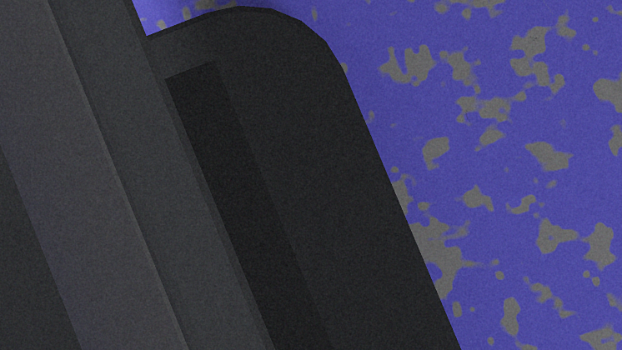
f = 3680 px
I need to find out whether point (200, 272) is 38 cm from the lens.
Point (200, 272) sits 38.9 cm from the camera.
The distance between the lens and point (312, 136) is 89.6 cm.
